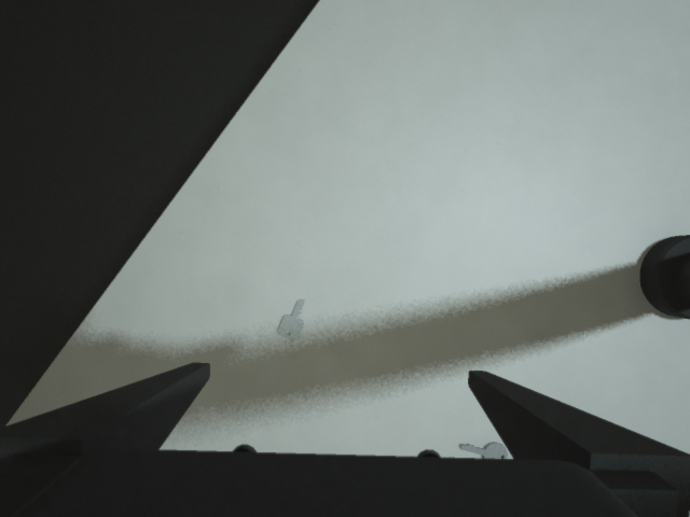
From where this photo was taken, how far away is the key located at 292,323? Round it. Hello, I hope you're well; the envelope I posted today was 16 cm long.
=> 38 cm
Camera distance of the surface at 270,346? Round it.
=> 38 cm
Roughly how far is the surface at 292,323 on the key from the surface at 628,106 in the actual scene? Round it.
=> 44 cm
